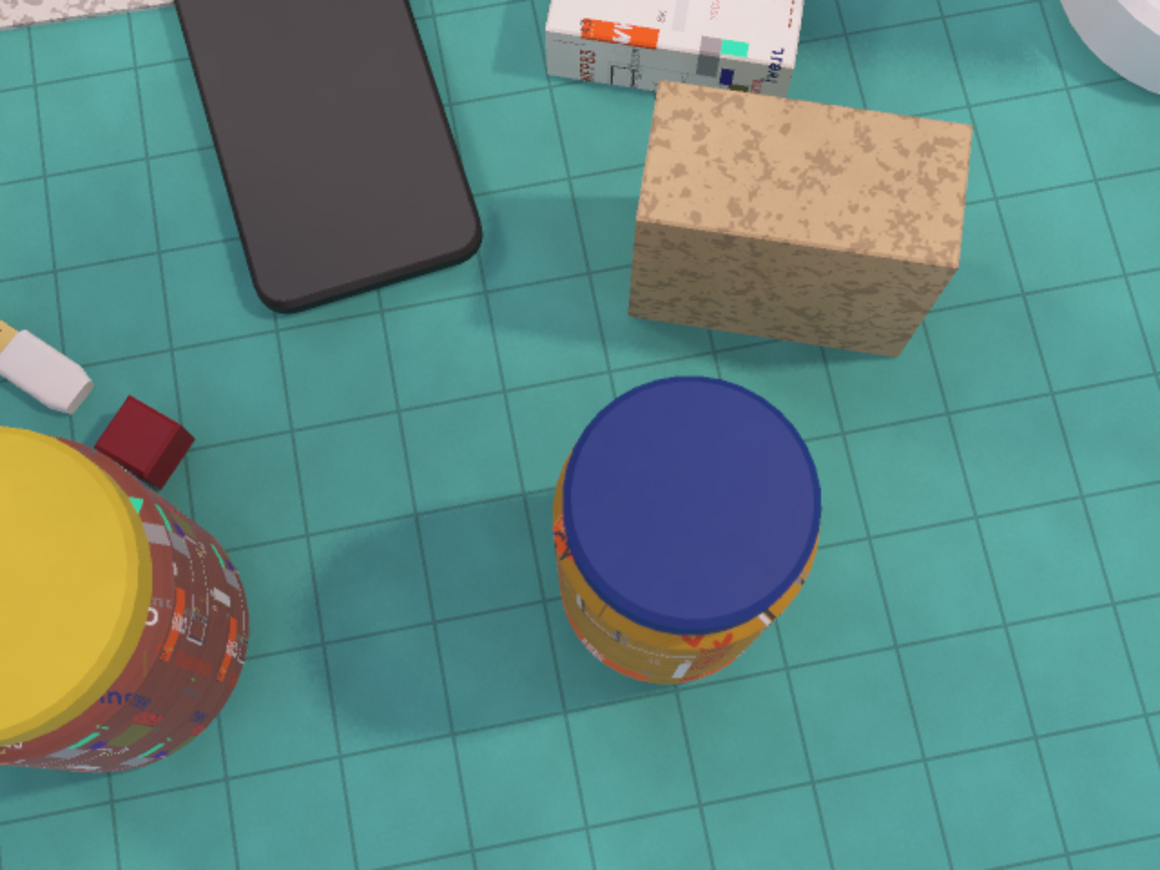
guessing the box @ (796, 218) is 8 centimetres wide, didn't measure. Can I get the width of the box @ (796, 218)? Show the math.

Depth ≈ 37.3 cm
Opposite edges: (641, 198), (960, 245)
Span in the image = √((960 − 641)² + (245 − 198)²) = 322 px
Focal length ≈ 1430 px
True span = depth × span in the image / focal length = 37.3 × 322 / 1430 = 8.4 cm
